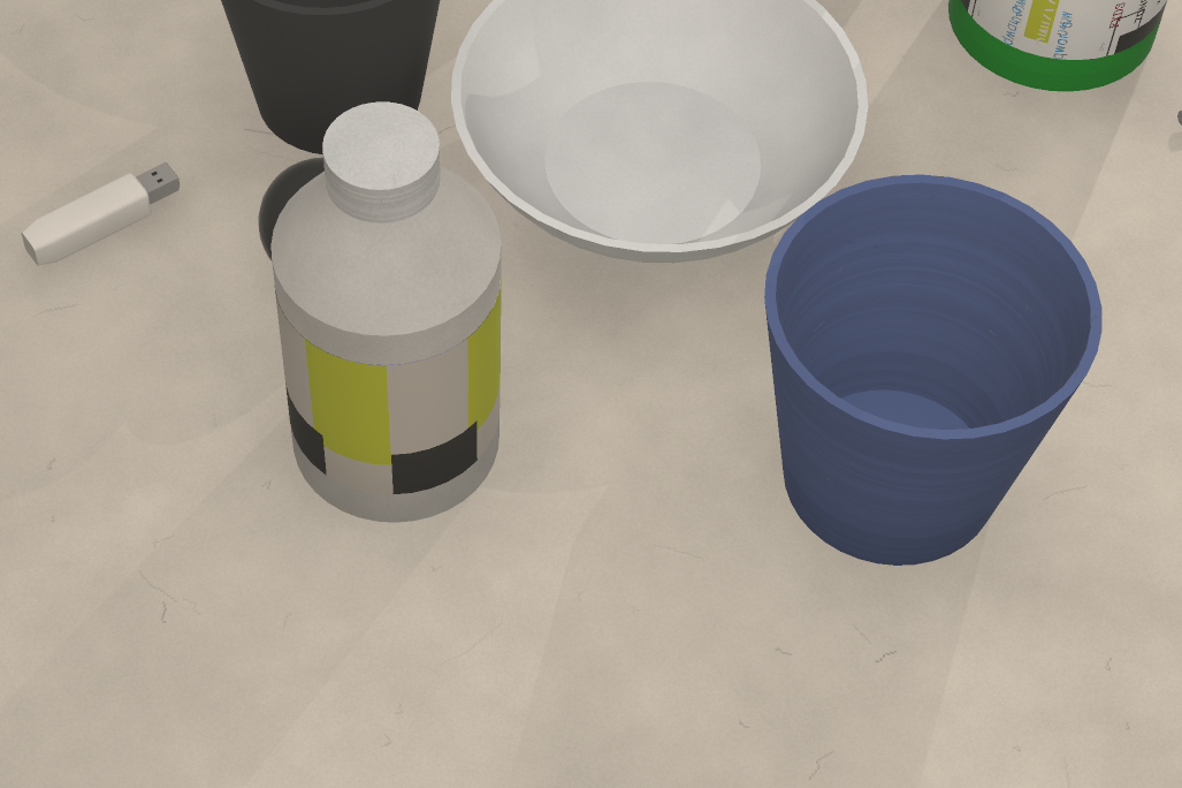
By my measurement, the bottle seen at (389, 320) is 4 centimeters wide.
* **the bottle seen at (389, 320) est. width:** 4 centimeters
